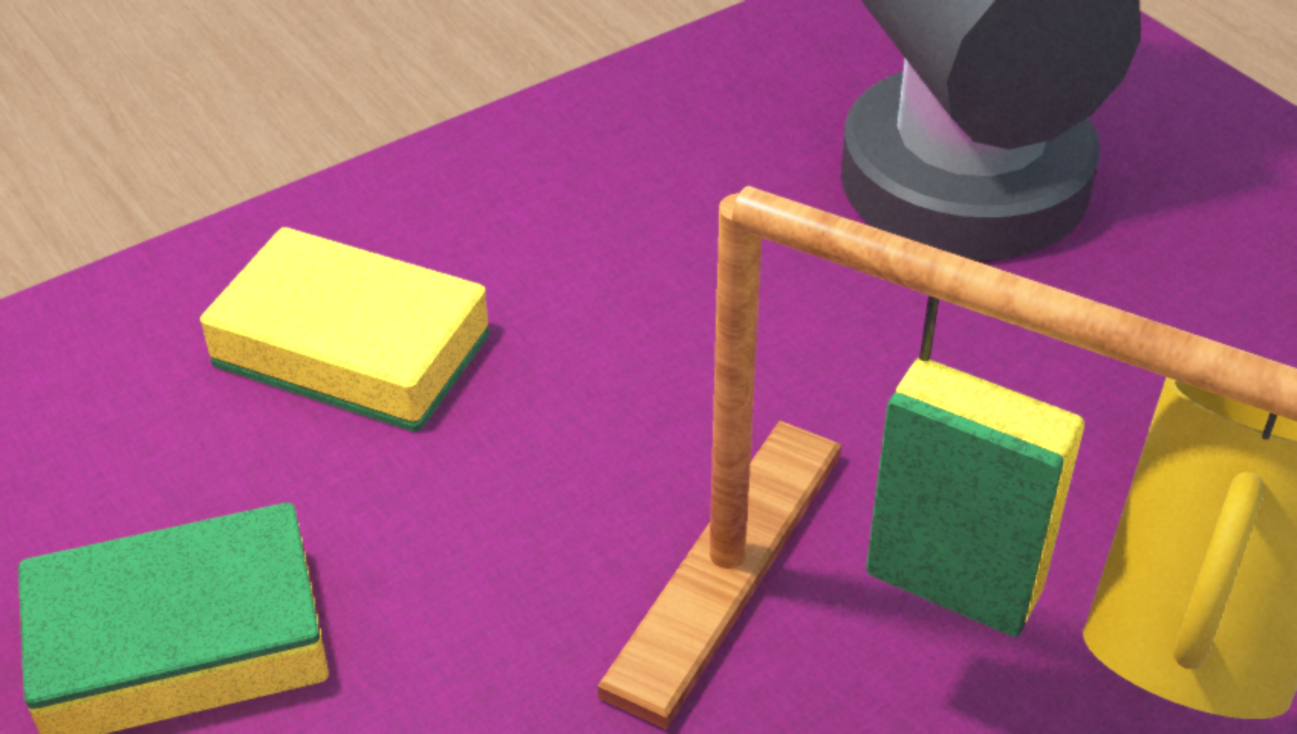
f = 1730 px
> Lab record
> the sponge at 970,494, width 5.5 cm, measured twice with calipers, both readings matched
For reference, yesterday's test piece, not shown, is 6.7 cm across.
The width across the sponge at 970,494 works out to 5.5 cm.
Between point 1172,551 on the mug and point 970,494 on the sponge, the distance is 5.8 cm.
